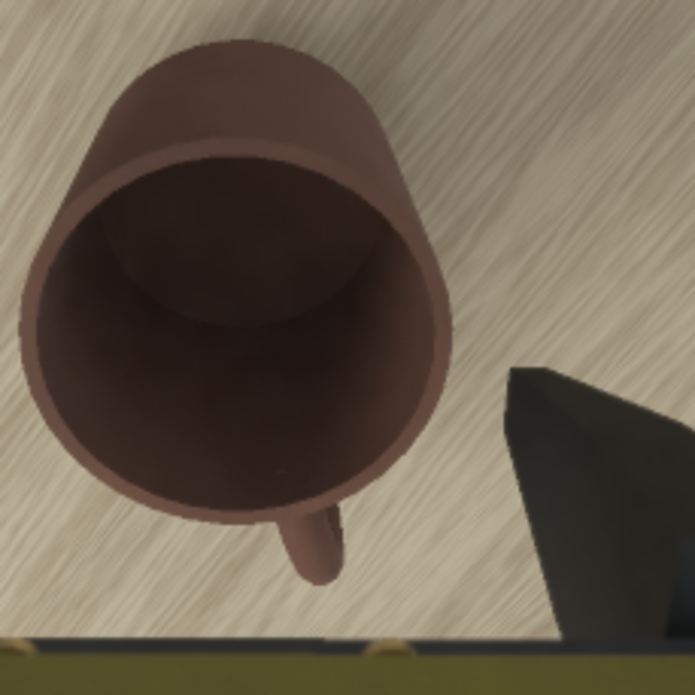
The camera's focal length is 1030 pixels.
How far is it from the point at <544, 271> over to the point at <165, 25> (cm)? 11 cm
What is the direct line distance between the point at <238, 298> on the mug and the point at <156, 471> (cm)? 7 cm
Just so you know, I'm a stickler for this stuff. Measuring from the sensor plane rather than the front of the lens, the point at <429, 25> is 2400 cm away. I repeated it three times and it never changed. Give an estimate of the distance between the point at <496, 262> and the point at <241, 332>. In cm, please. 7 cm
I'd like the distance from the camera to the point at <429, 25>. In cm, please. It looks closer to 23 cm, so I'd double-check that 2400 cm.
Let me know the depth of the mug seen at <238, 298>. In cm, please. 25 cm
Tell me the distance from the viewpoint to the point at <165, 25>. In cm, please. 22 cm
